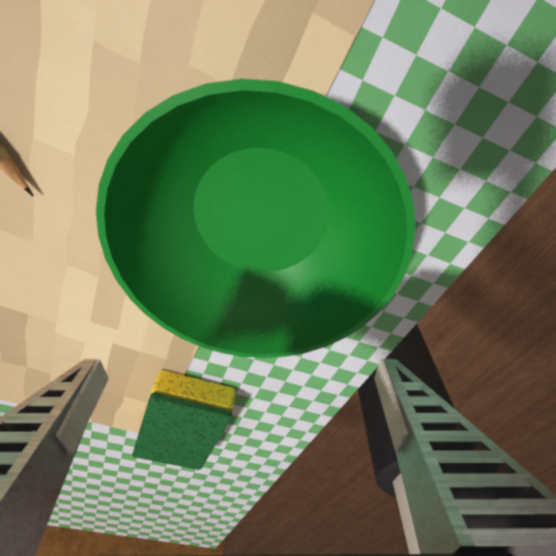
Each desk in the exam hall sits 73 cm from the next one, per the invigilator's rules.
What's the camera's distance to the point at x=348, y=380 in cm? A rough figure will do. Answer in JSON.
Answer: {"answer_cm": 24}
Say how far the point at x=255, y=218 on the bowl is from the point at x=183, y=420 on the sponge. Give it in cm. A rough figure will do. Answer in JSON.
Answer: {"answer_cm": 16}
